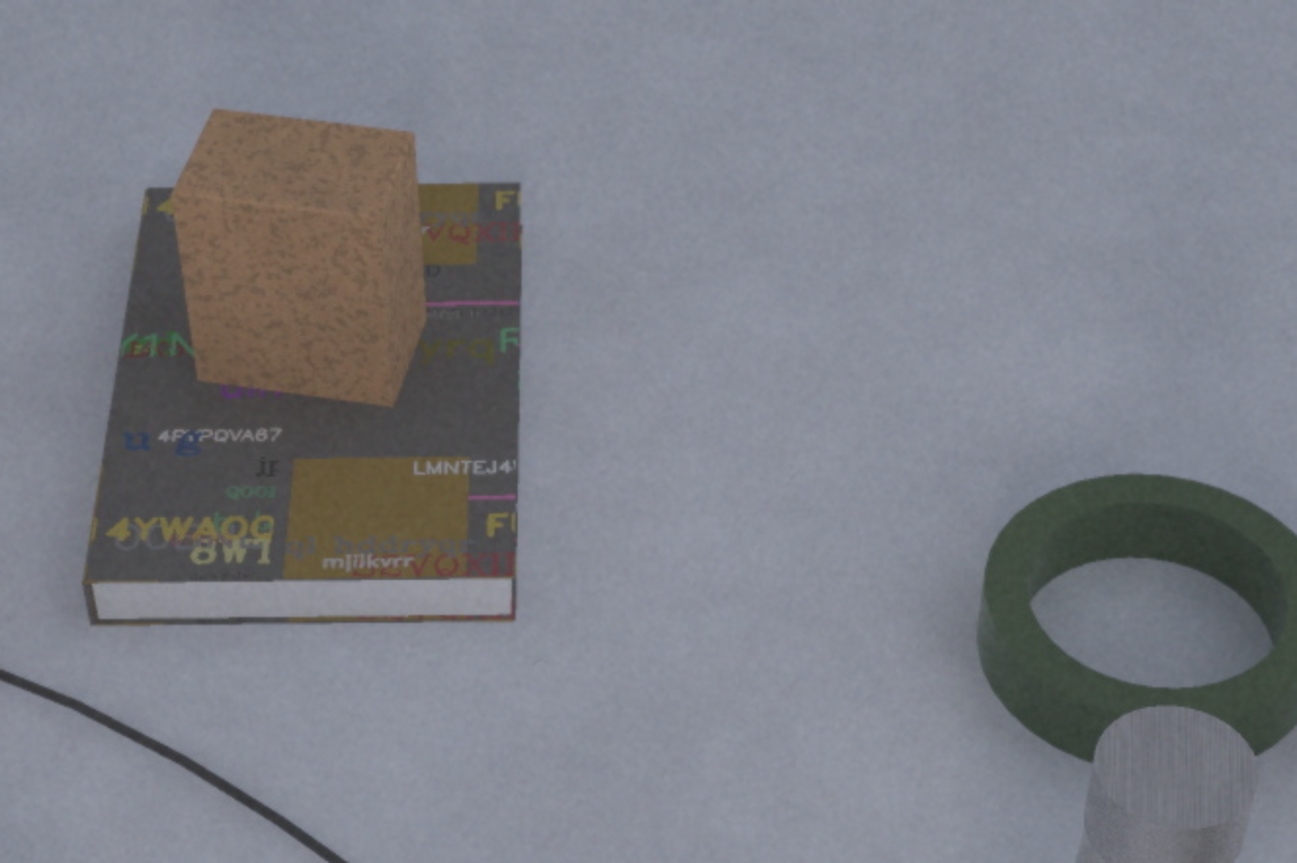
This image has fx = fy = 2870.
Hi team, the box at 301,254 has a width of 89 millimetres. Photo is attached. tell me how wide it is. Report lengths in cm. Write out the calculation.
True size = 8.9 cm, as given
So the width is 8.9 cm.
